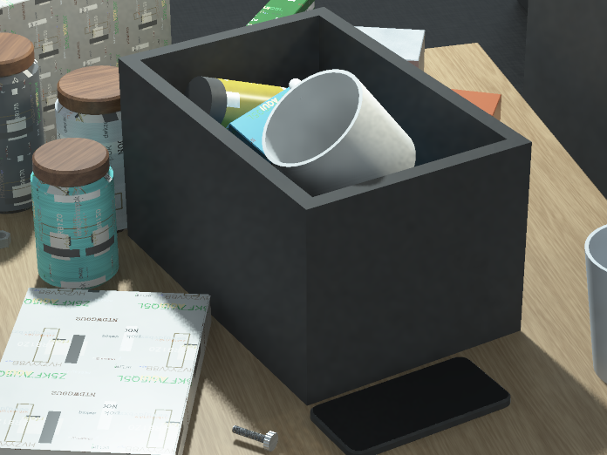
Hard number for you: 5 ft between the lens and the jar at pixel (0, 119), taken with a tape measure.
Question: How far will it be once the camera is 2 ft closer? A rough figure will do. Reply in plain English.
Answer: That would be 3 ft.

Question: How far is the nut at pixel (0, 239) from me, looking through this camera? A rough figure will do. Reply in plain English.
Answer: The nut at pixel (0, 239) is at a depth of 5 ft.

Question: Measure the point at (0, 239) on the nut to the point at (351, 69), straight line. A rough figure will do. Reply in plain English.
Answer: Taking depth into account, the point at (0, 239) on the nut and the point at (351, 69) are 1 ft apart.

